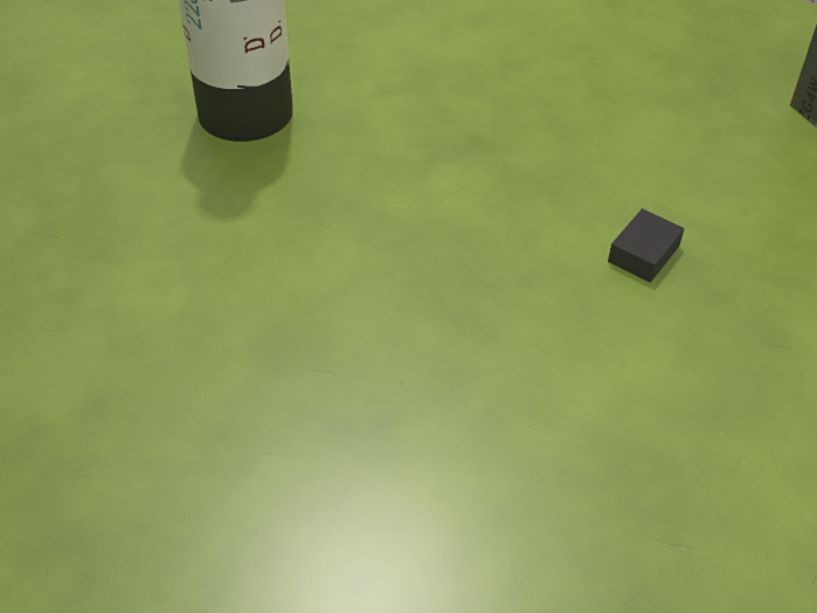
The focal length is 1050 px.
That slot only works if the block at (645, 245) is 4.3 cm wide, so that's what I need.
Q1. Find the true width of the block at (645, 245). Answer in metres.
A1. approximately 0.03 m

